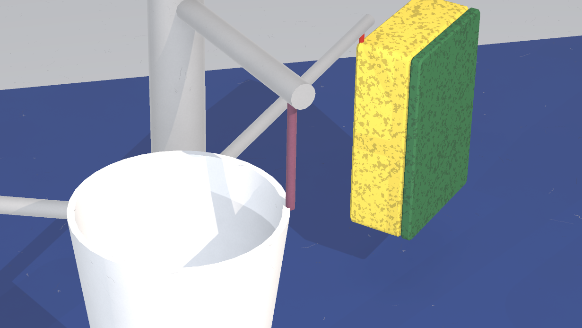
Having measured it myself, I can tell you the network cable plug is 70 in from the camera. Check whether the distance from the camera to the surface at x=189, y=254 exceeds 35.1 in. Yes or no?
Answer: no
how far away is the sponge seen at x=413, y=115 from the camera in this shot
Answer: about 37.2 in
